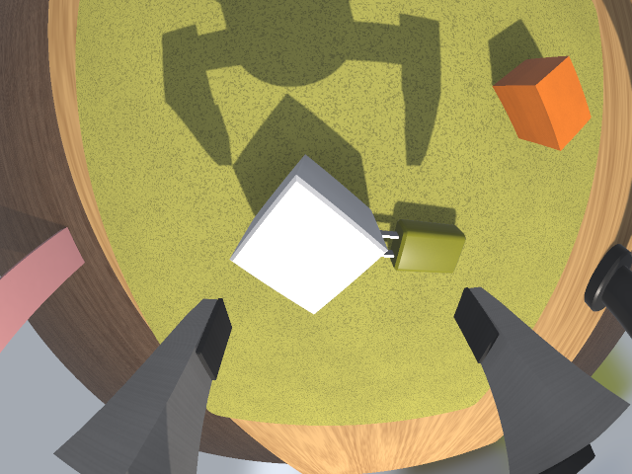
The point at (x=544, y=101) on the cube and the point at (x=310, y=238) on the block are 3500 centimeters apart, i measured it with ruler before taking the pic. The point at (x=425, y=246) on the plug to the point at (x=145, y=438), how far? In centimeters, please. 14.7 centimeters
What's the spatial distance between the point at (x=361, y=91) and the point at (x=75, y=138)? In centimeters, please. 20.8 centimeters
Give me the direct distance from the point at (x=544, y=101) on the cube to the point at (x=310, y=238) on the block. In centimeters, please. About 13.2 centimeters, going by the photo. Is 3500 centimeters a typo?
